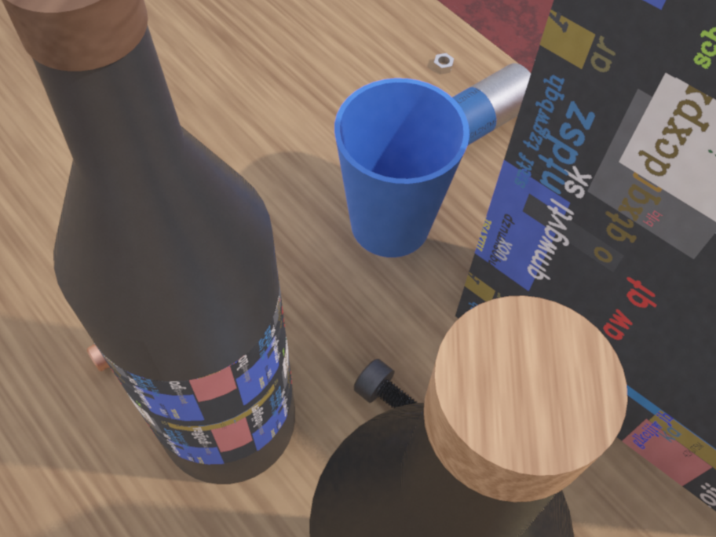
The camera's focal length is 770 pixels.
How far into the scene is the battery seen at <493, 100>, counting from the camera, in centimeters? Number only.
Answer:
50.8
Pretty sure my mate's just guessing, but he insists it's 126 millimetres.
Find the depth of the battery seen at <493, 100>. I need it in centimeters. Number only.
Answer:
50.8
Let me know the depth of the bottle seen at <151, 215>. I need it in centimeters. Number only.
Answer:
22.1
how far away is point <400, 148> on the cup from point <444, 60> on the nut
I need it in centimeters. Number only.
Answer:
12.5
